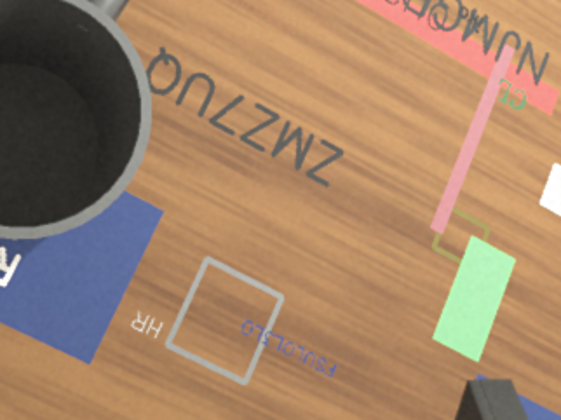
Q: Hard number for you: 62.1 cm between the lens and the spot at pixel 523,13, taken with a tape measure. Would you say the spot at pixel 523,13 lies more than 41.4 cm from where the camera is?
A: yes
